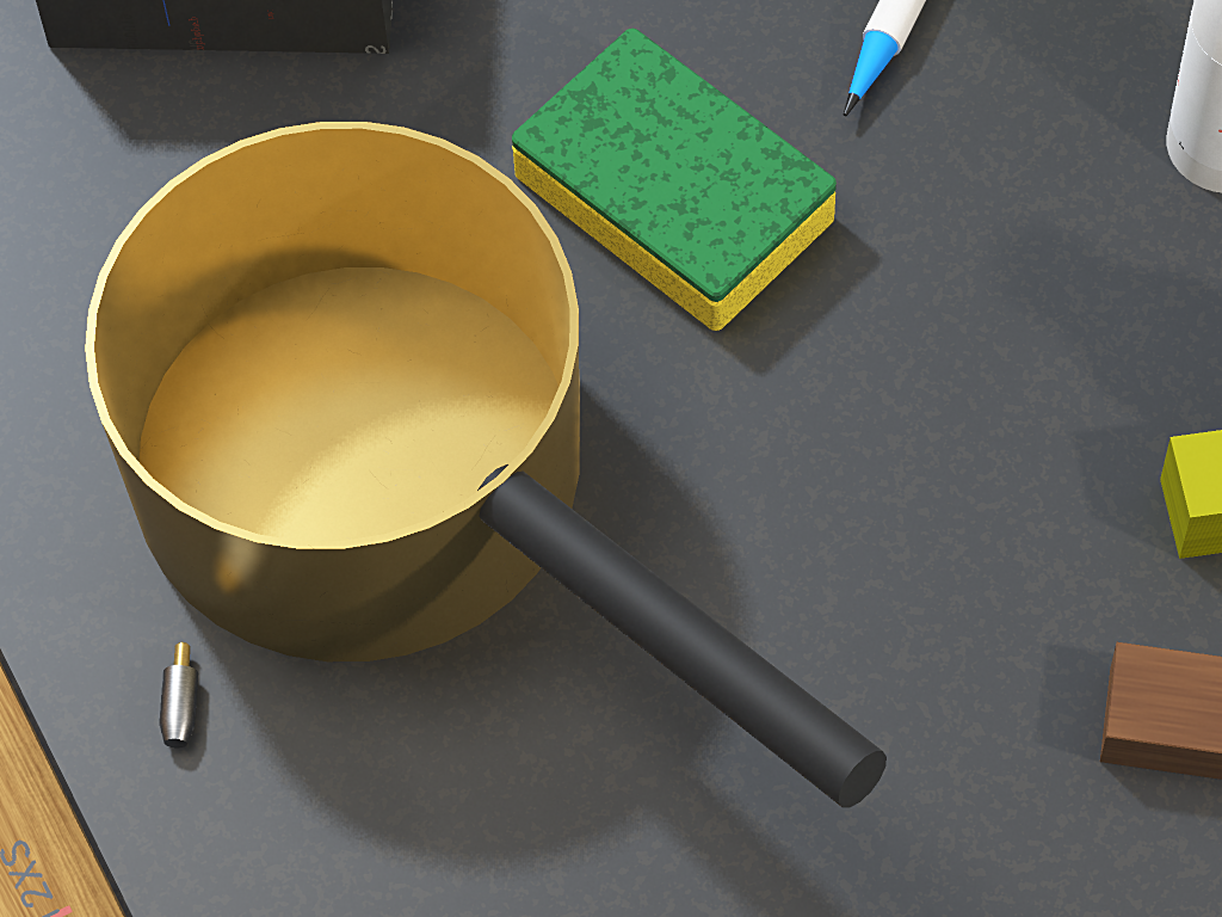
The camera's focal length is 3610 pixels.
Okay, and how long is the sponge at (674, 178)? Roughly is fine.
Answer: 11 centimeters
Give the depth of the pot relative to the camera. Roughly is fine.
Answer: 133 centimeters
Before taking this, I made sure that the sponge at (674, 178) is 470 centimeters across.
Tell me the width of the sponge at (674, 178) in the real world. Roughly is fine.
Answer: About 7 centimeters, going by the photo. Is 470 centimeters a typo?
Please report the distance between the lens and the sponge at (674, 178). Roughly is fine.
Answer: 134 centimeters
